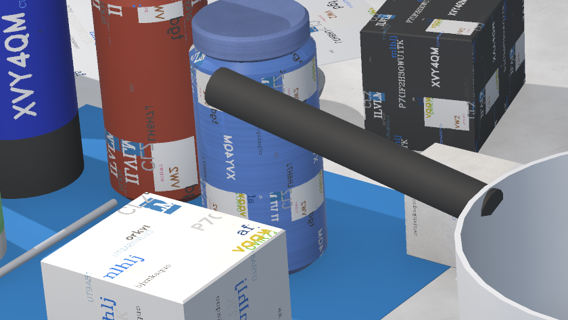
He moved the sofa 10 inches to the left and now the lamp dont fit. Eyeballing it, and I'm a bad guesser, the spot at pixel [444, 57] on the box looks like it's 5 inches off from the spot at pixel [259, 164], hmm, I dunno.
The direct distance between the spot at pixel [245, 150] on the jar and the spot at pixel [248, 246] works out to 14 inches.
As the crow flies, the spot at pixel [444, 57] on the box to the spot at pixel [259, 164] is 7 inches.
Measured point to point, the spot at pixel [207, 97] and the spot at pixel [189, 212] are 11 inches apart.
